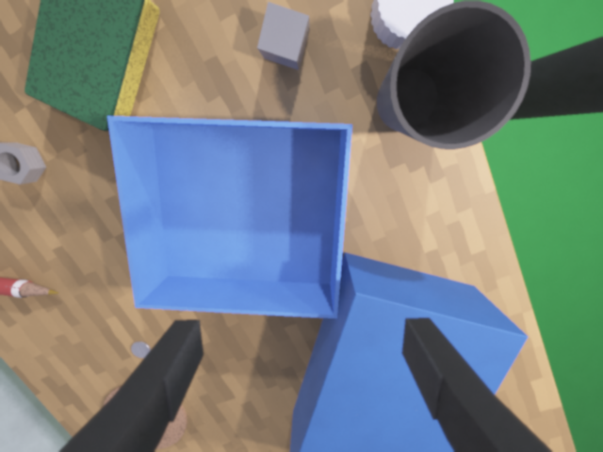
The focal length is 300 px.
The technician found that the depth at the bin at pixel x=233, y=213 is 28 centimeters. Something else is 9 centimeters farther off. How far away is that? 37 centimeters
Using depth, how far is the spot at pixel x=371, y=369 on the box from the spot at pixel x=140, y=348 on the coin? 25.3 centimeters
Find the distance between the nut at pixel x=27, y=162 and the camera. 26.1 centimeters
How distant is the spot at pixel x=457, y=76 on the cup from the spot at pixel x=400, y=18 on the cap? 5.7 centimeters
